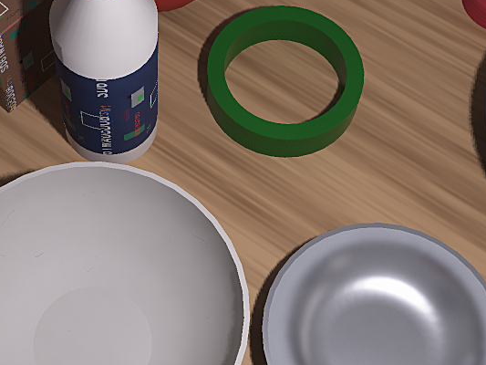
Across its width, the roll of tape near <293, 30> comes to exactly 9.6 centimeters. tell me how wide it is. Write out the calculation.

Physical size ~ 9.6 cm (given)
There's nothing to calculate: the width is 9.6 cm.
